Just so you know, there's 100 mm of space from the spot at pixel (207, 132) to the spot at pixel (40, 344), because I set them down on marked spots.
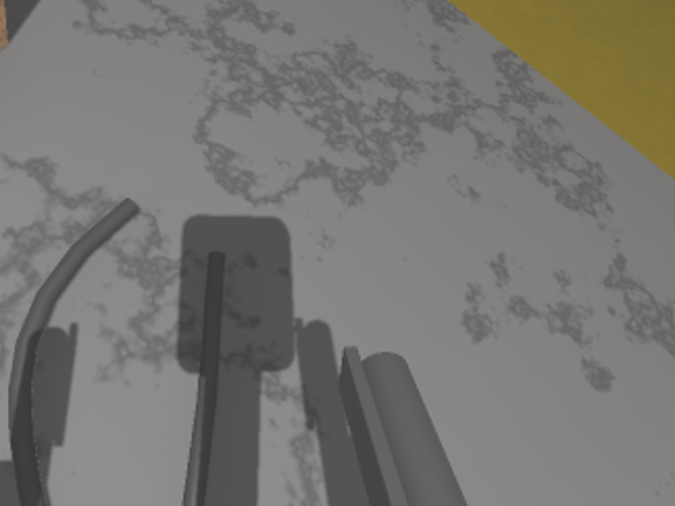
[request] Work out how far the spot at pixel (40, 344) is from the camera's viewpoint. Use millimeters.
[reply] ~156 mm.
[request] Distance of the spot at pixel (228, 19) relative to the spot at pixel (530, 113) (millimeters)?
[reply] ~152 mm.
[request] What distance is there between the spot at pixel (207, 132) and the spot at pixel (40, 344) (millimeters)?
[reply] 100 mm.
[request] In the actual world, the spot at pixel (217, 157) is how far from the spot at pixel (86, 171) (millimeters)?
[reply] ~49 mm.
